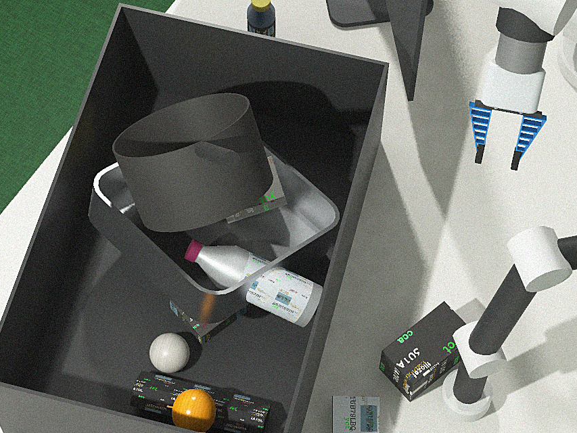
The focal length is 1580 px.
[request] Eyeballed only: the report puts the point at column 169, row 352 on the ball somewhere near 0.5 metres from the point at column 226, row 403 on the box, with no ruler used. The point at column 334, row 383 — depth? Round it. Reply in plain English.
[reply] The scene depth at the point at column 334, row 383 is 2.3 metres.
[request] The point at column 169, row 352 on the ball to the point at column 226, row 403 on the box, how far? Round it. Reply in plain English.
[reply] From the point at column 169, row 352 on the ball to the point at column 226, row 403 on the box it is 0.1 metres.
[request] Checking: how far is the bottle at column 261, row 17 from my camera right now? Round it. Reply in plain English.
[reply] The camera sees the bottle at column 261, row 17 at a depth of 2.4 metres.
